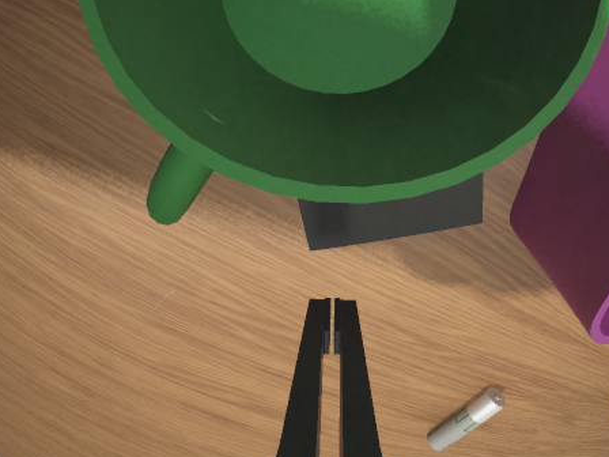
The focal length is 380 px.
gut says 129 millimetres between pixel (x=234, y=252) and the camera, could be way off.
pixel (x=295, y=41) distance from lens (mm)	121
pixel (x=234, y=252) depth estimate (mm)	173
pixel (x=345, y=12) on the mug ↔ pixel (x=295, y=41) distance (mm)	20
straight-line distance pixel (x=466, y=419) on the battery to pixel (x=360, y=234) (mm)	187
